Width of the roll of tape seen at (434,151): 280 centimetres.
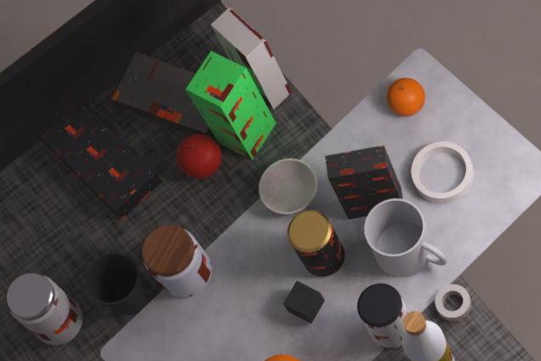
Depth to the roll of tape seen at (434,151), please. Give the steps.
280 centimetres can't be right, so I'll go by the picture.
Real size ≈ 9.6 cm
Edges: (413, 182), (471, 163)
Apparent size = sqrt((471 - 413)^2 + (182 - 163)^2) = 61 px
Focal length ≈ 1750 px
Distance from the camera = focal length * real size / apparent size = 1750 * 9.6 / 61 = 275.4 cm
